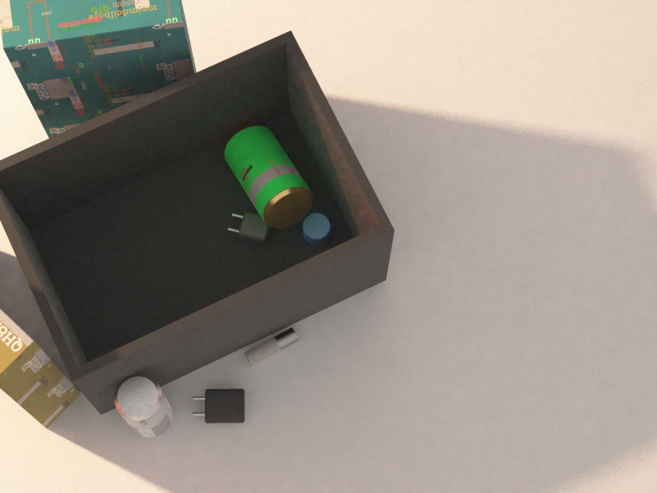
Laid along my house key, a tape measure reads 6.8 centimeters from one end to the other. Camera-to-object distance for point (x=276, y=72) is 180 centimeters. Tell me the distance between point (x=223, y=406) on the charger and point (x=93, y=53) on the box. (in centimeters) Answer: approx. 45 centimeters
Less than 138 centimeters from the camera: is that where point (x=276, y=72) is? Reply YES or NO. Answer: NO
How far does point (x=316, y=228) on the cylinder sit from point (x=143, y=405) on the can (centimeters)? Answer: approx. 33 centimeters
